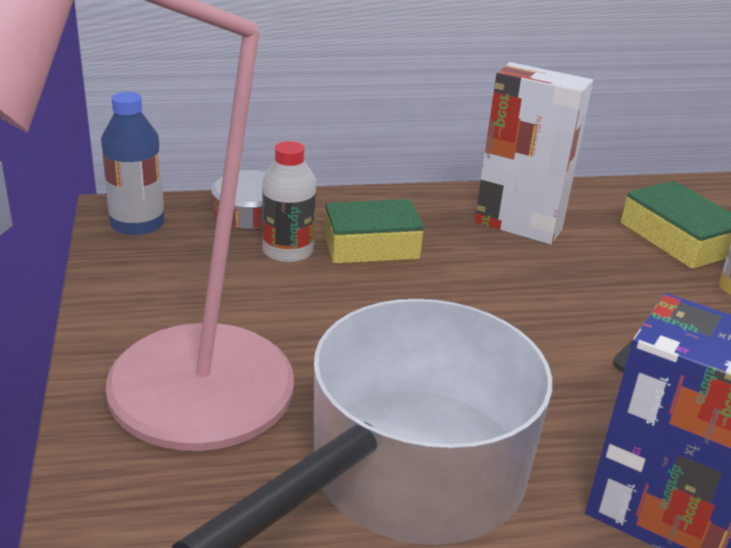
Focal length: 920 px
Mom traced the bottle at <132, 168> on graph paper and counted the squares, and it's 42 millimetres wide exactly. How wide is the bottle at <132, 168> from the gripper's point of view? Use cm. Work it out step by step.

True size = 4.2 cm (as stated)
Answer: 4.2 cm
